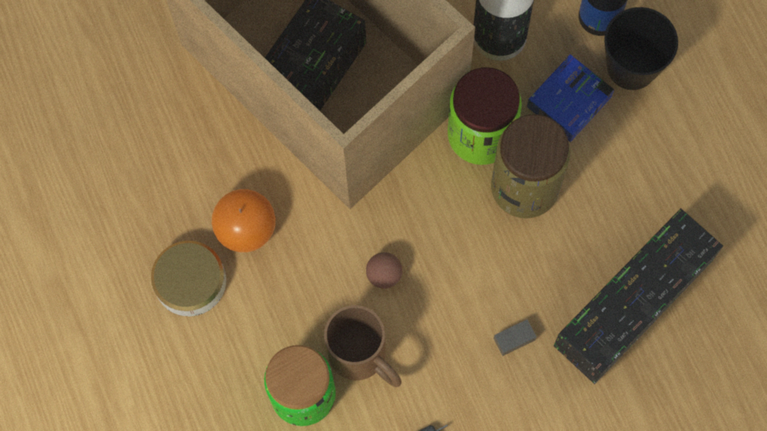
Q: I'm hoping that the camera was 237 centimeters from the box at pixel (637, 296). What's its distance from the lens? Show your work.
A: Physical span ≈ 6.7 cm
Opposite edges: (616, 274), (659, 316)
Span in pixels = sqrt((659 - 616)^2 + (316 - 274)^2) = 60 px
Focal length ≈ 1580 px
Distance from the camera = focal length * physical span / span in pixels = 1580 * 6.7 / 60 = 176.4 cm
